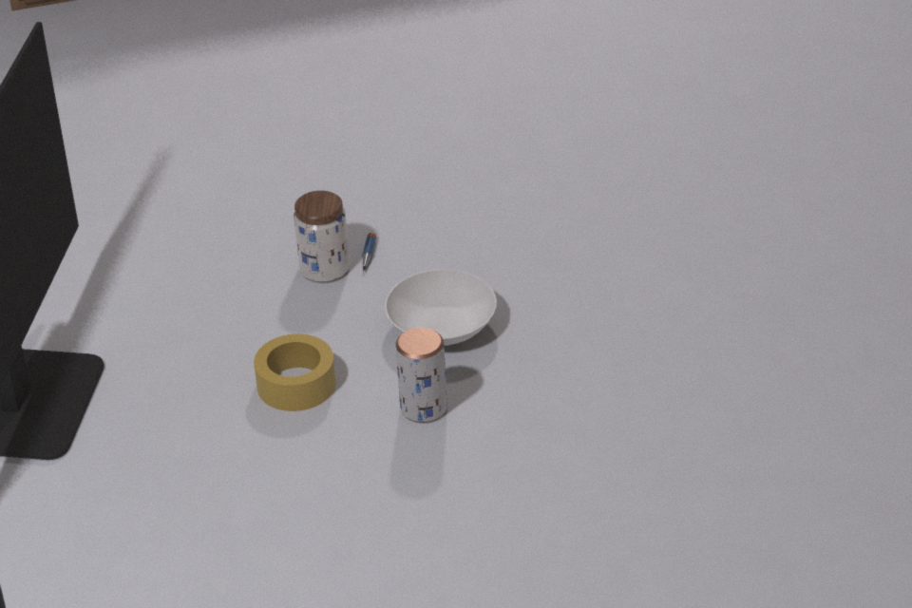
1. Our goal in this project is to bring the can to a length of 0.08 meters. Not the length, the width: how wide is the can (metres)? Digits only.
0.06
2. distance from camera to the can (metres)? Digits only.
2.99
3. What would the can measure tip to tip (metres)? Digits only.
0.13
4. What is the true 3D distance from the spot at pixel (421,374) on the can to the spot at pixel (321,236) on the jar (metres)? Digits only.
0.35
